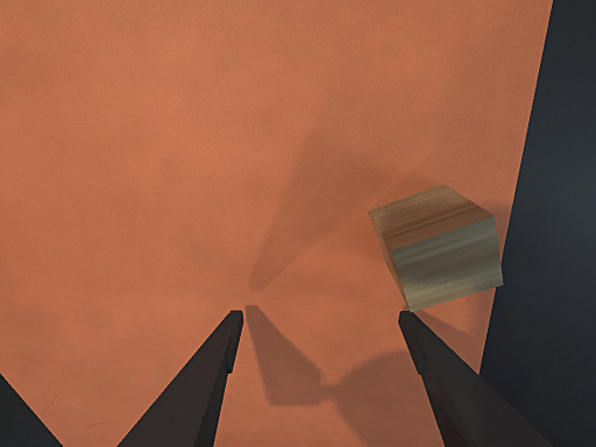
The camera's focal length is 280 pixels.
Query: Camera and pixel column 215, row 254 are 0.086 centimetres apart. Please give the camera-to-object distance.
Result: I think there's been a mix-up: it looks like 14.5 centimetres, not 0.086 centimetres.
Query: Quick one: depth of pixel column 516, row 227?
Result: 14 centimetres
